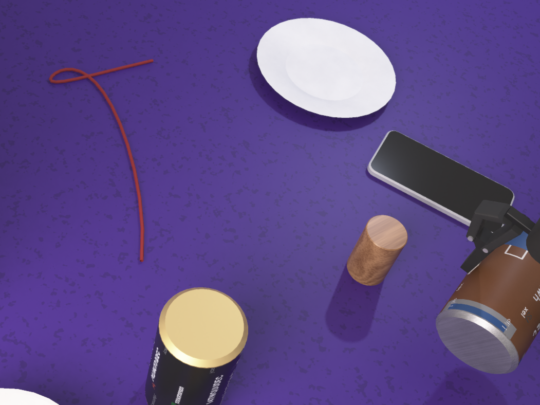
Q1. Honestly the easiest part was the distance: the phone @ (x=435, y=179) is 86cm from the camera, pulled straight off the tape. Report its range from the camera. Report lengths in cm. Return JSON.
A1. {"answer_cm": 86}

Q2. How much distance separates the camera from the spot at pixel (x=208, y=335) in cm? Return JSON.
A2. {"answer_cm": 55}

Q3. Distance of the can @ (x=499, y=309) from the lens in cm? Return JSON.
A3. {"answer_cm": 62}

